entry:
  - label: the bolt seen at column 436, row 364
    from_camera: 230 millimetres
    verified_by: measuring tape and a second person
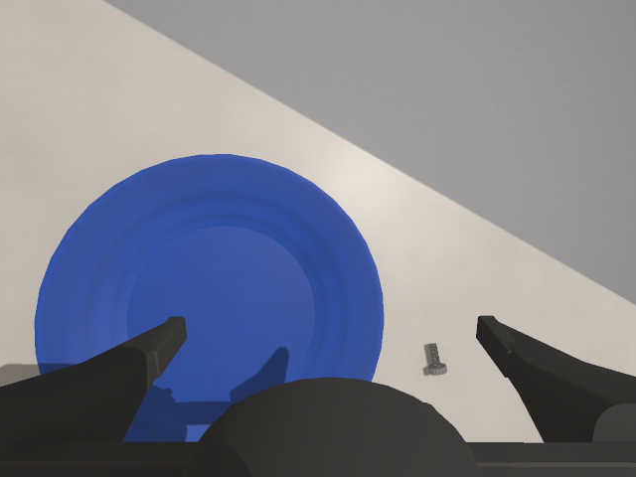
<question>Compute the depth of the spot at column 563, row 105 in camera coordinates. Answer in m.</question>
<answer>1.056 m.</answer>
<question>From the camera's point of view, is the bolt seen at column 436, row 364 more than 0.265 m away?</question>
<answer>No.</answer>
